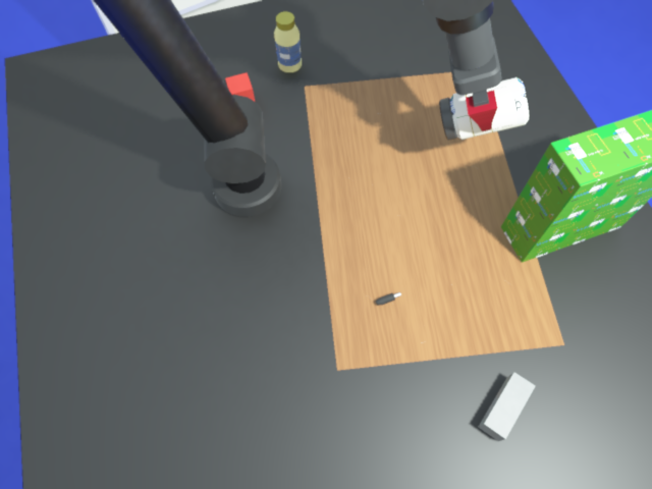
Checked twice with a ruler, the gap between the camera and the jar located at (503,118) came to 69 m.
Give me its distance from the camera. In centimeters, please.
About 68.6 centimeters, going by the photo. Is 69 m a typo?
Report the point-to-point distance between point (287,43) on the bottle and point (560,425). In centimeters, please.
70.7 centimeters
